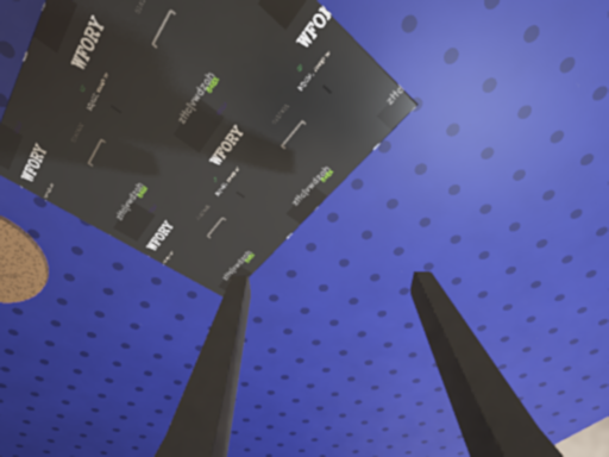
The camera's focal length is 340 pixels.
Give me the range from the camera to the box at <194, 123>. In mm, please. 162
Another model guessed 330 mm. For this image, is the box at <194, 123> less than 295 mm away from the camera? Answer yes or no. yes
